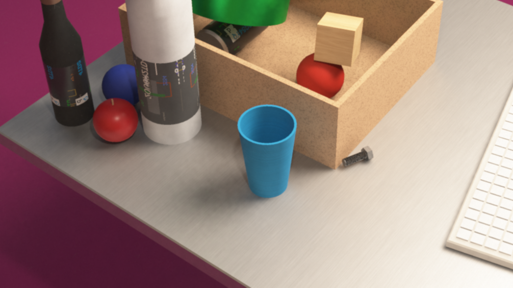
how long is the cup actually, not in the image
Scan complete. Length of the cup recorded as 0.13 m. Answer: 0.13 m
